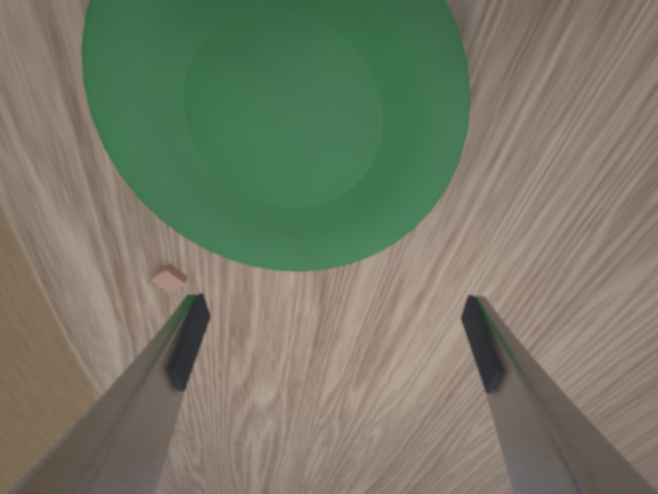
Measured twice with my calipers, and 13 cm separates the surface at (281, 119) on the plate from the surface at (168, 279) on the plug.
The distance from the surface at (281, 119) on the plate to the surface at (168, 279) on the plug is 13 cm.
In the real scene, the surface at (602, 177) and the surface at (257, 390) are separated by 30.3 cm, point to point.
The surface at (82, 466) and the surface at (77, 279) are 23.2 cm apart.
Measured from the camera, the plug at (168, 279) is 23.3 cm away.
